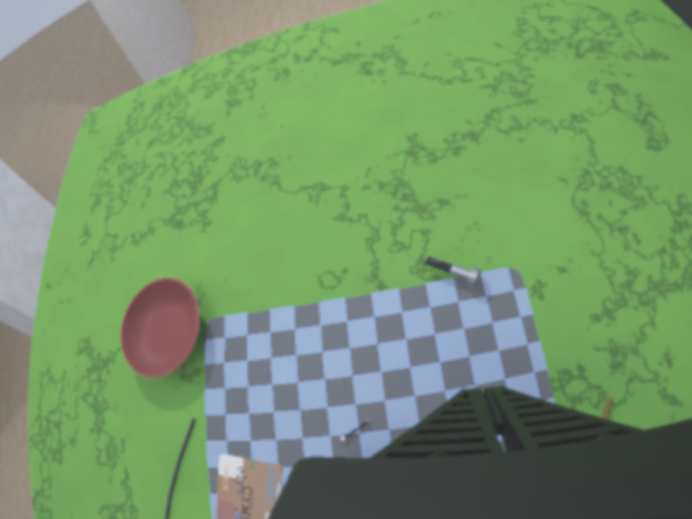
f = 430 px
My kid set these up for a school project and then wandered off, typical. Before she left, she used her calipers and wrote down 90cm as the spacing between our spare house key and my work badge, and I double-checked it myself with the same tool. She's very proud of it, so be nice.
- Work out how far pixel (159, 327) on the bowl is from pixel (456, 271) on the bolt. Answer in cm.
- 26.6cm
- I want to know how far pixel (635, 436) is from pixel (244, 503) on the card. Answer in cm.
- 30cm
